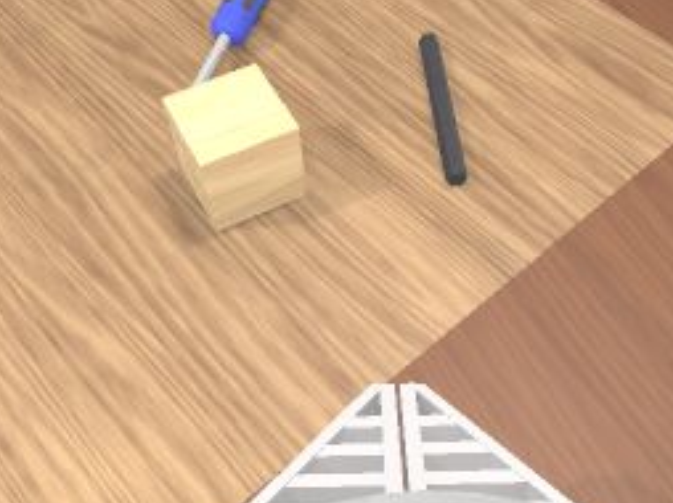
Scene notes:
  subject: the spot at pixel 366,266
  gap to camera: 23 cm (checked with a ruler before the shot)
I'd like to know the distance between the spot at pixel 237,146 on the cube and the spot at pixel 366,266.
roughly 4.6 cm
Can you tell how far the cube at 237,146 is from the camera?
roughly 21.9 cm
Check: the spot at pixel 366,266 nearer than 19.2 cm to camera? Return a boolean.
false
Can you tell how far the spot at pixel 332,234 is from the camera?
roughly 23.6 cm
